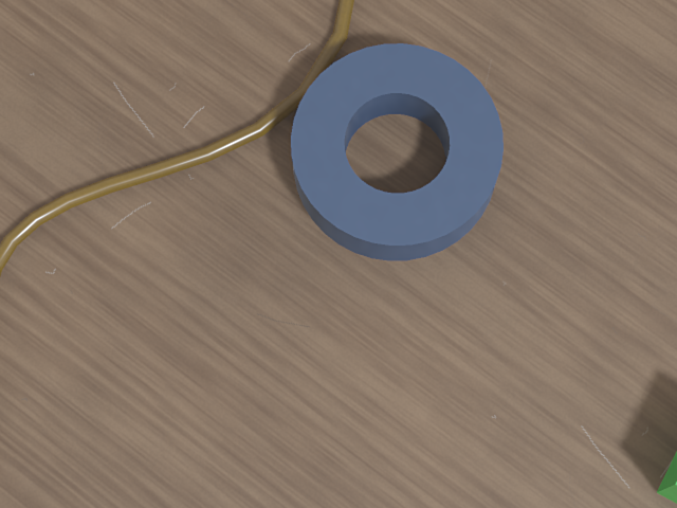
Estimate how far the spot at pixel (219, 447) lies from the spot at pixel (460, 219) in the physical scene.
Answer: 10 centimeters
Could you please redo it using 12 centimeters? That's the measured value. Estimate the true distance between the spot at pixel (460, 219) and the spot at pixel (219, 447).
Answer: 12 centimeters
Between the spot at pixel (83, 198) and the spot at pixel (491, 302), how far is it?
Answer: 15.7 centimeters
